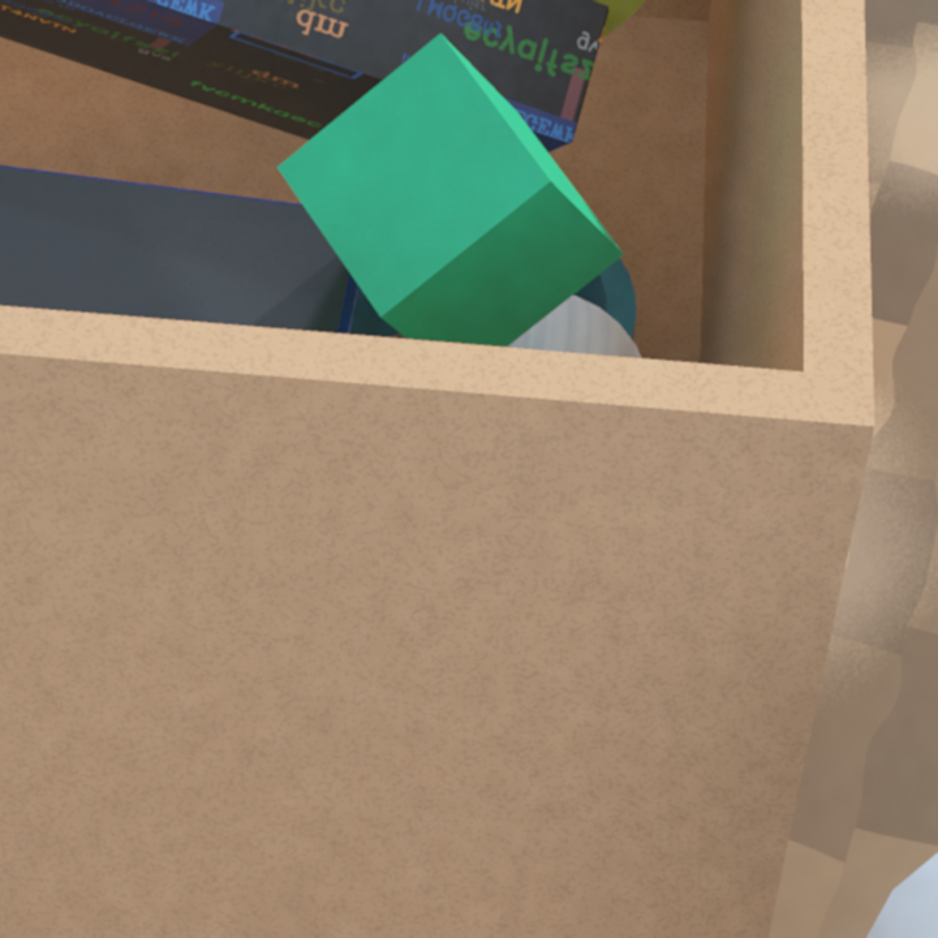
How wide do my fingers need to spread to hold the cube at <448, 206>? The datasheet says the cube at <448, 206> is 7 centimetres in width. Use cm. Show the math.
Physical size = 7.0 cm (as stated)
There's nothing to calculate: the width is 7.0 cm.
